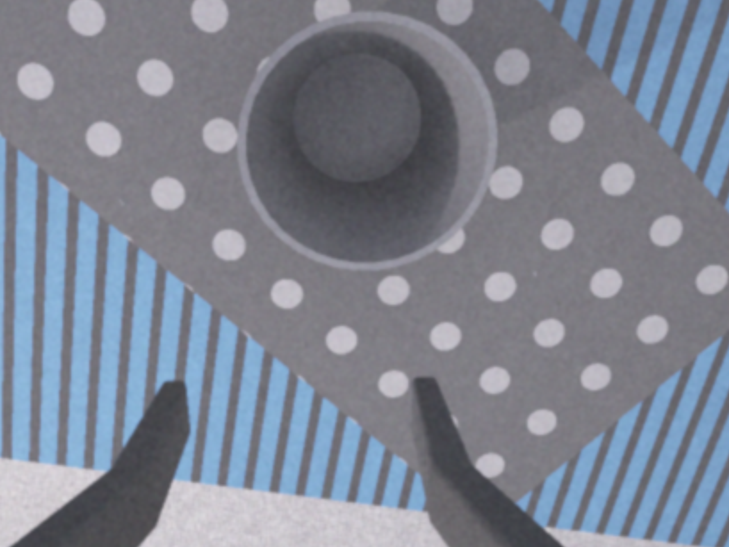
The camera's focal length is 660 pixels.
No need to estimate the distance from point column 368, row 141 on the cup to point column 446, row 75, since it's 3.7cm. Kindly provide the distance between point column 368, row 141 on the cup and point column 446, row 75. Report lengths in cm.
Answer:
3.7
